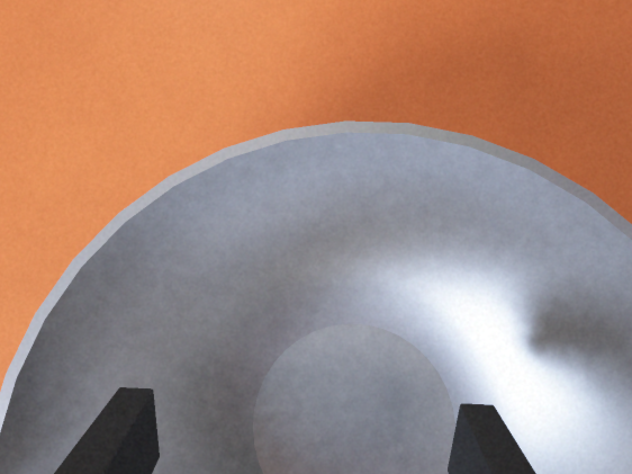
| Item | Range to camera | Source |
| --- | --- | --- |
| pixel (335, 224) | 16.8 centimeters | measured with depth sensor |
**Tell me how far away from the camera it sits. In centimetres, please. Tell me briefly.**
No need to estimate: it's 16.8 centimeters.

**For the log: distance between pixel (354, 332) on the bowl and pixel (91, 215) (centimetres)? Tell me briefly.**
I get 13.8 centimeters.

